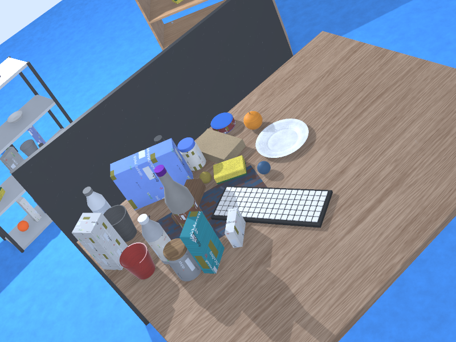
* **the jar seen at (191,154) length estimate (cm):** 12
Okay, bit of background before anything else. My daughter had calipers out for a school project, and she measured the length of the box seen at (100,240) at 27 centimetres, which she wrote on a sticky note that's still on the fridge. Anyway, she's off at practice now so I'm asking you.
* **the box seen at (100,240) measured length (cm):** 27
